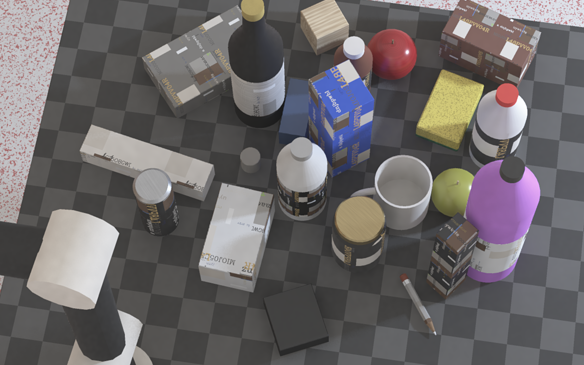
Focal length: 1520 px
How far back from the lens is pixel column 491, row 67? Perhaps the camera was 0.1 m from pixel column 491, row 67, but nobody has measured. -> 2.23 m.
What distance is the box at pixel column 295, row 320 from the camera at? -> 2.1 m.
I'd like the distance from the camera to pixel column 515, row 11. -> 3.16 m.
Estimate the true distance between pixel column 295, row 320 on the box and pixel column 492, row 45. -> 0.49 m.
